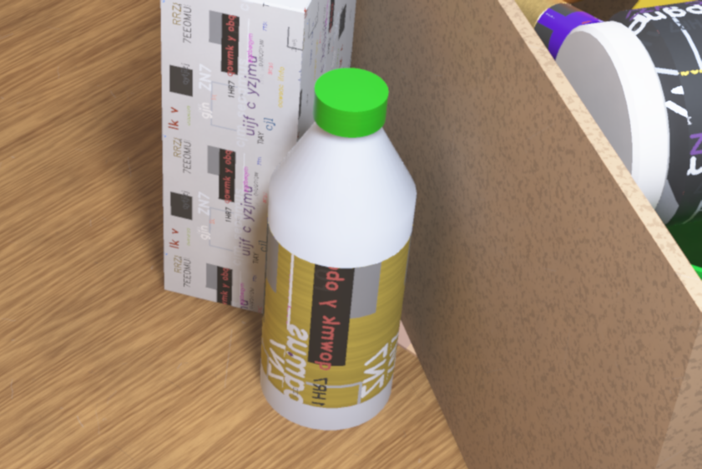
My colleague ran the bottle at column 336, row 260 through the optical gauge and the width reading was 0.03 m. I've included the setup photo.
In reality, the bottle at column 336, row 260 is 0.03 m wide.
